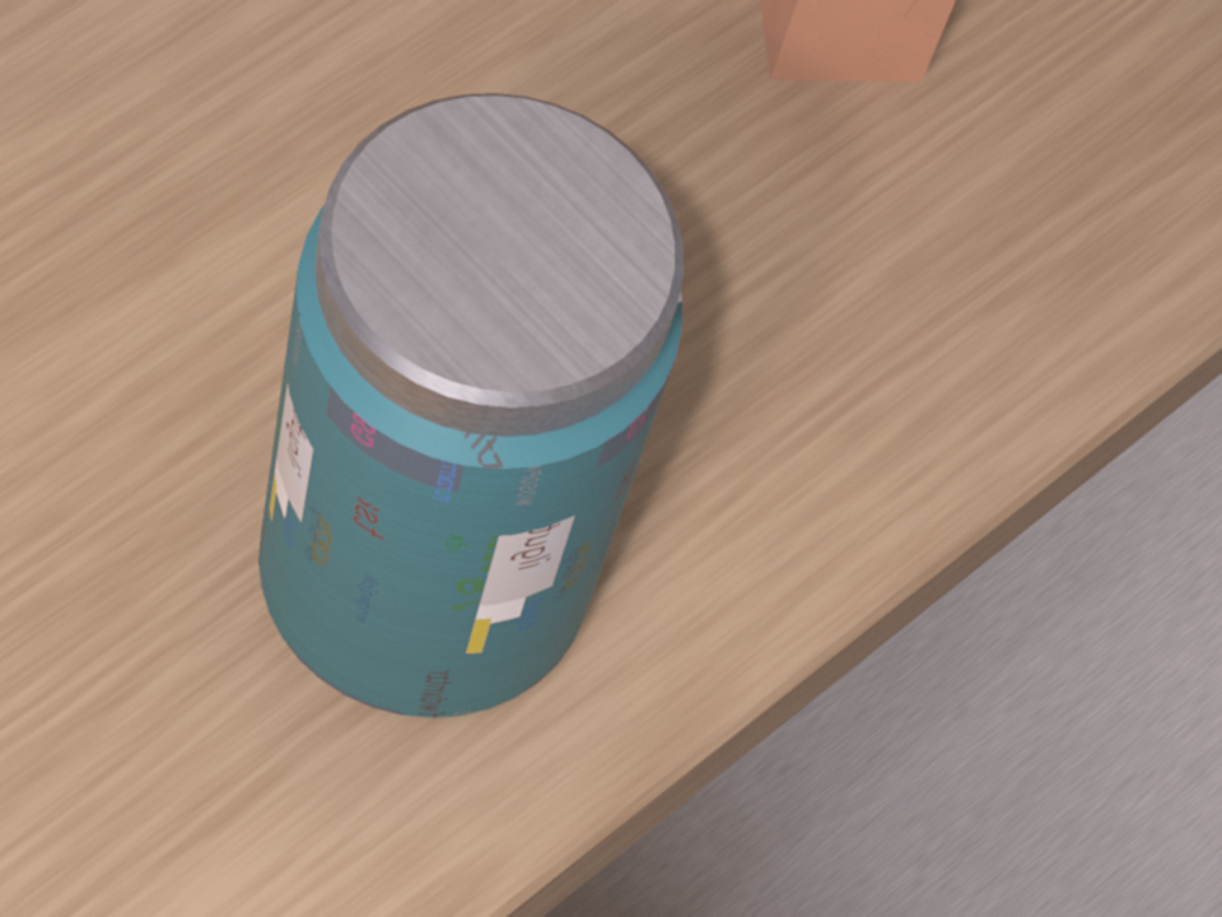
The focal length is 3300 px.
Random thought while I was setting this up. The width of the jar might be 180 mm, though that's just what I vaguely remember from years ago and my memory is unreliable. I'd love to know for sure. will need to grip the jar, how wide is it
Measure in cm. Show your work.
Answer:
Depth: about 62.3 cm
Endpoints: (286, 361), (641, 450)
Span in pixels = sqrt((641 - 286)^2 + (450 - 361)^2) = 366 px
Actual span = depth * span in pixels / focal length = 62.3 * 366 / 3300 = 6.9 cm
